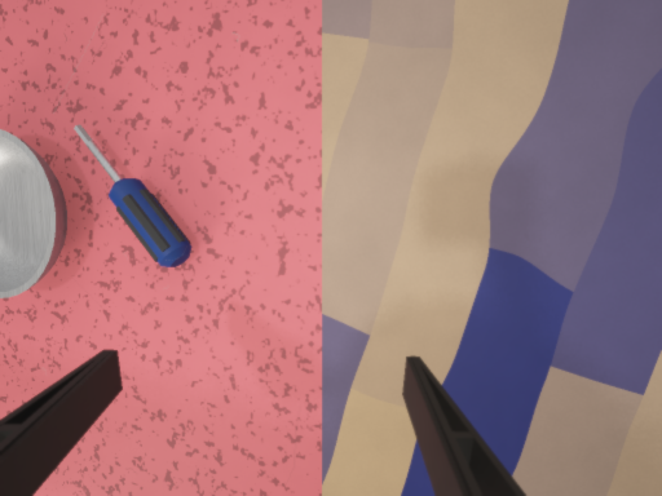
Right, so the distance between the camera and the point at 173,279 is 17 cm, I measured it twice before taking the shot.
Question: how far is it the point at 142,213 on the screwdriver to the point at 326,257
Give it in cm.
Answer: 8 cm

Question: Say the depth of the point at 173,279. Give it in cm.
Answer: 17 cm

